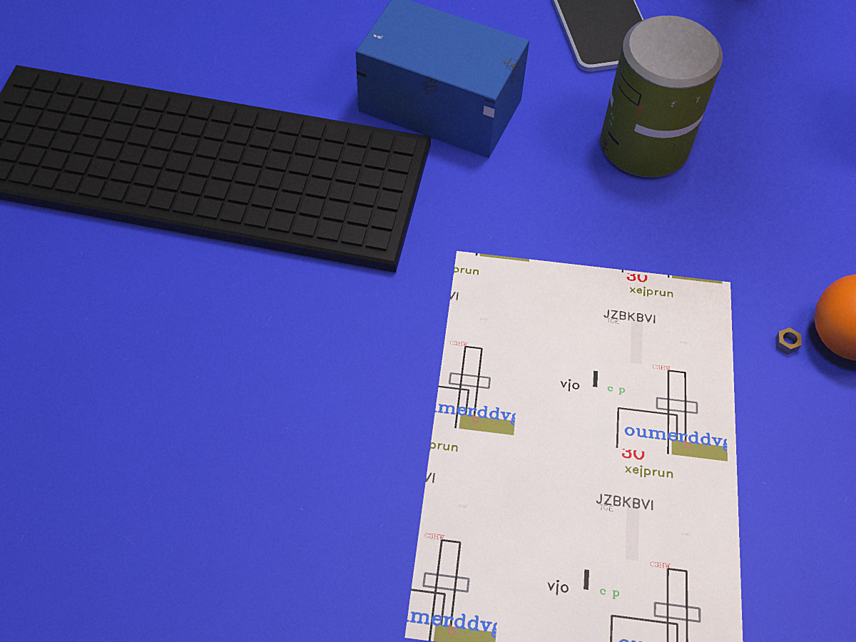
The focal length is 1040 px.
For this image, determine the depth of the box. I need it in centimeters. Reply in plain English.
The box is at a depth of 80.1 centimetres.

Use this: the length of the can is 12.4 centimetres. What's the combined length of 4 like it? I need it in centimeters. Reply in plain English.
That would be 49.6 centimetres.

